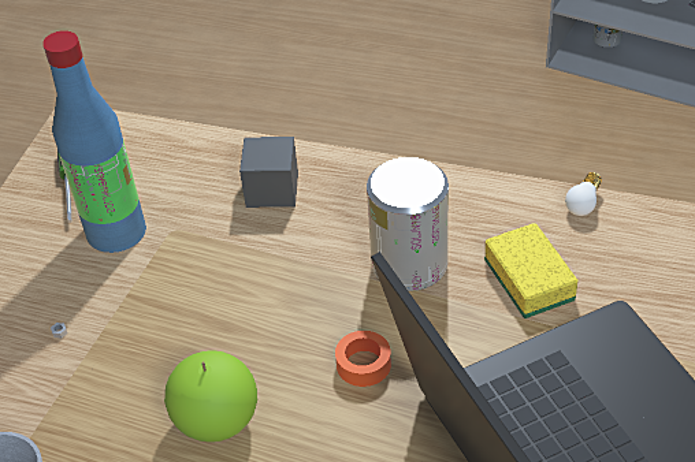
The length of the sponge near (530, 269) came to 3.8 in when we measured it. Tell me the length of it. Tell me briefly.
Along its longest axis, the sponge near (530, 269) measures 3.8 in.

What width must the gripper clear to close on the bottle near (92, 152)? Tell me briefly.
The width across the bottle near (92, 152) works out to 2.5 in.

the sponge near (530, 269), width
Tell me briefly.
The true width of the sponge near (530, 269) is 2.6 in.

